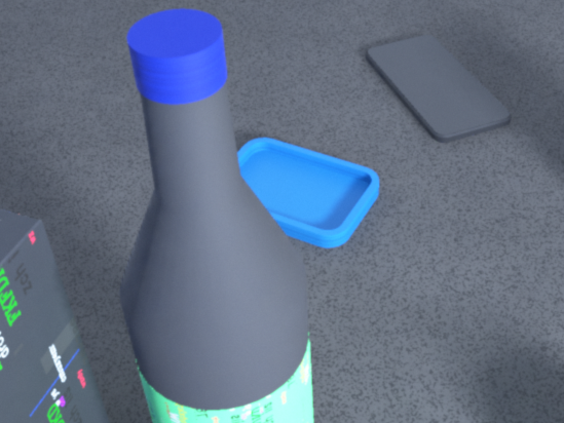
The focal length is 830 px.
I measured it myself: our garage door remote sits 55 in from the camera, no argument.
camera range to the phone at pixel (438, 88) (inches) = 29.2
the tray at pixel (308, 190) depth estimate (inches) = 25.9
